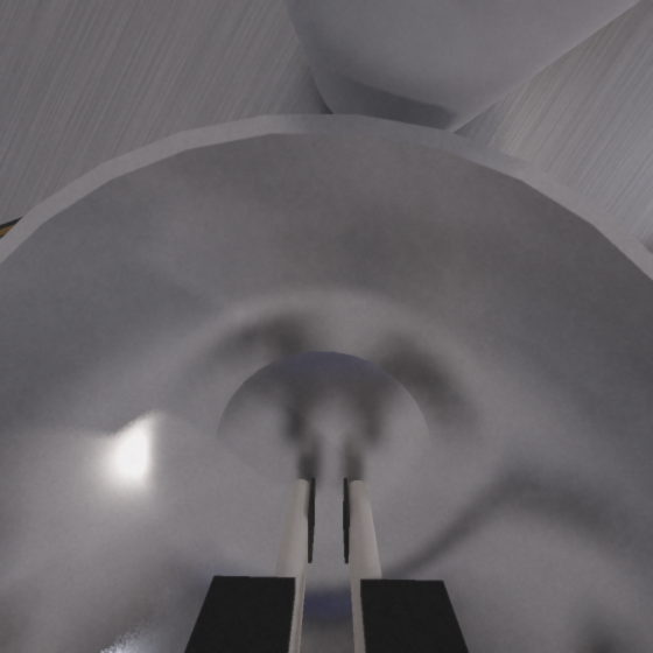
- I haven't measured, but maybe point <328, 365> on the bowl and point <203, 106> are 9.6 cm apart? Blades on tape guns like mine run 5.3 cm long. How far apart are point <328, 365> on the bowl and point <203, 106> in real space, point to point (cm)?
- 8.6cm
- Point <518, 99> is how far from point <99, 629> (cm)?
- 19cm
